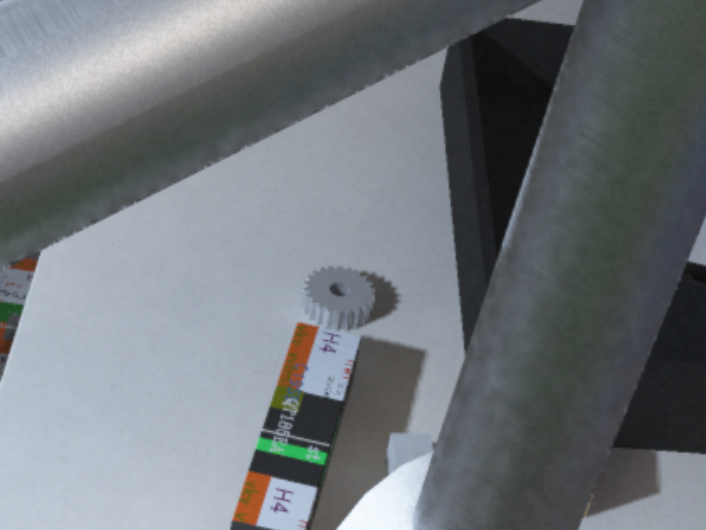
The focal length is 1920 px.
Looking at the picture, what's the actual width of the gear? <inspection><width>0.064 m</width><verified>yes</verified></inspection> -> 0.064 m
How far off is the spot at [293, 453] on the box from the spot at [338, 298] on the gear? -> About 0.241 m
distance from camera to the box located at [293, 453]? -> About 1.593 m
